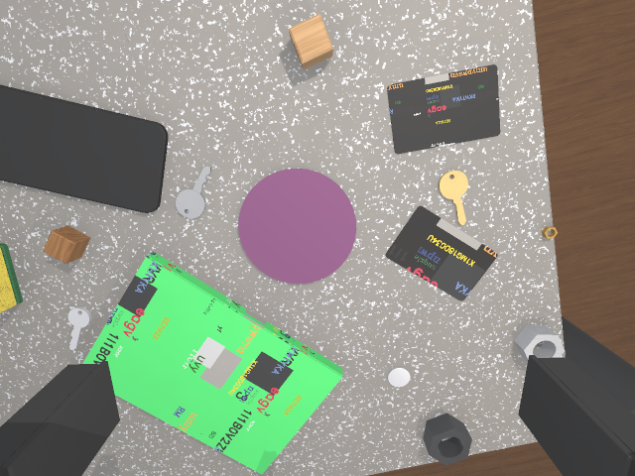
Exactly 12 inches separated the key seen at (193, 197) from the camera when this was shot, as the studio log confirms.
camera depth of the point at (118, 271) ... 12.9 inches
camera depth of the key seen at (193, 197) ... 12 inches
